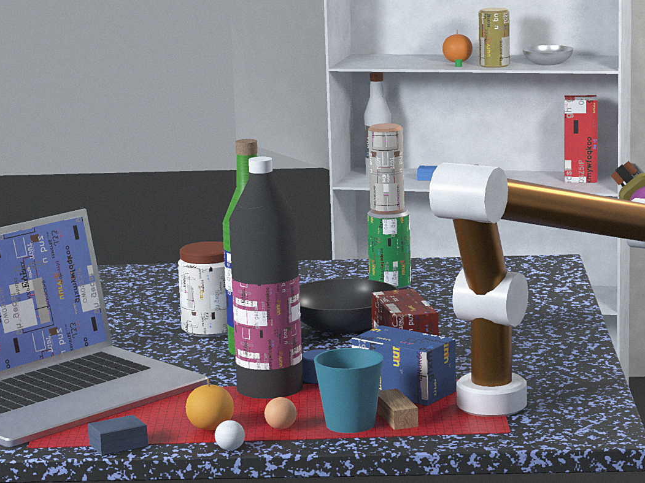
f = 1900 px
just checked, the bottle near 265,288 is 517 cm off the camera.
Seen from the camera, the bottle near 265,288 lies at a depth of 517 cm.
